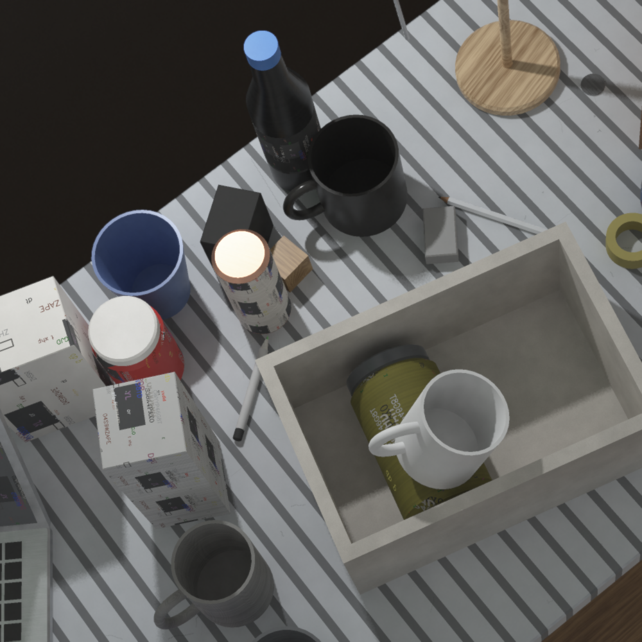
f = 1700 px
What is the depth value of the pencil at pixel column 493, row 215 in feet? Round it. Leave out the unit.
5
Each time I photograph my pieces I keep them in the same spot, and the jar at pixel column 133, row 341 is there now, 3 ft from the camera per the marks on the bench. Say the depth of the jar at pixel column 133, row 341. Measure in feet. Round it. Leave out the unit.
3
